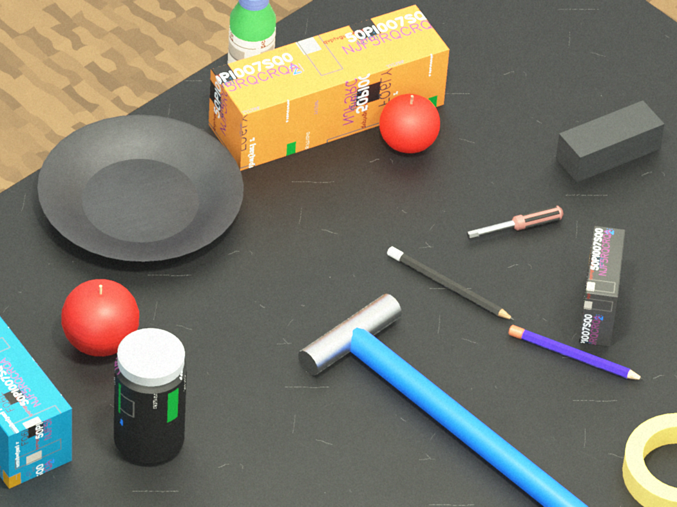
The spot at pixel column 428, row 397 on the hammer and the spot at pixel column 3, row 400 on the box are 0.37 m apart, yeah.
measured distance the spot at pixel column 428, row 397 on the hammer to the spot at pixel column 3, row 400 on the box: 0.37 m
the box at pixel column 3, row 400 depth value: 3.15 m
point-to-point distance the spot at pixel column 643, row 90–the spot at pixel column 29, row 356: 0.7 m
